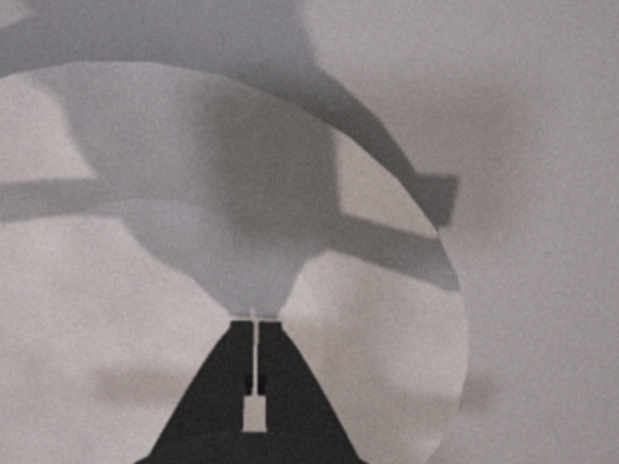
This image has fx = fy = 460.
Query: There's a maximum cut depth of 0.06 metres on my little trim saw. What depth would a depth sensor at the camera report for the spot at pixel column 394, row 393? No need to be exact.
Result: 0.16 metres.
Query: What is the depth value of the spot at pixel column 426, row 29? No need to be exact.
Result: 0.12 metres.
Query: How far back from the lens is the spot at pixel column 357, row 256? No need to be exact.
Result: 0.14 metres.
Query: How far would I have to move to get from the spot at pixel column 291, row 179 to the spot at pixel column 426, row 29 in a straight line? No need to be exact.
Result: 0.05 metres.
